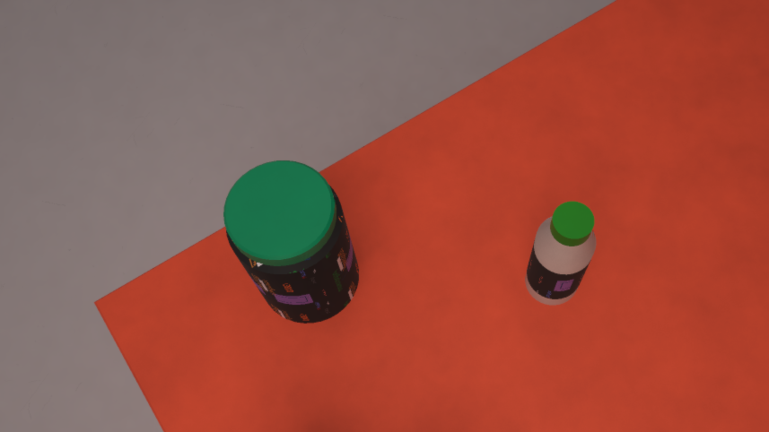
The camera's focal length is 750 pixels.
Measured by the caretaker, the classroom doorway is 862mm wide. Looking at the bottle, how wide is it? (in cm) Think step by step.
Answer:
Distance from the camera ≈ 56.4 cm
Edge pixels: (534, 243), (588, 262)
Size in the image = sqrt((588 - 534)^2 + (262 - 243)^2) = 57 px
Physical size = distance from the camera * size in the image / focal length = 56.4 * 57 / 750 = 4.3 cm
